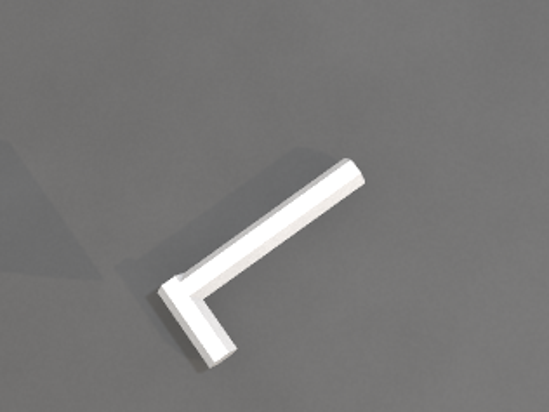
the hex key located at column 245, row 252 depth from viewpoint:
185 mm
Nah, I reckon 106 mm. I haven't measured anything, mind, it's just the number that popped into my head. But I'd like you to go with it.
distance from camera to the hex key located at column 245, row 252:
185 mm
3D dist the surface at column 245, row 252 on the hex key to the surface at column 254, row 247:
2 mm
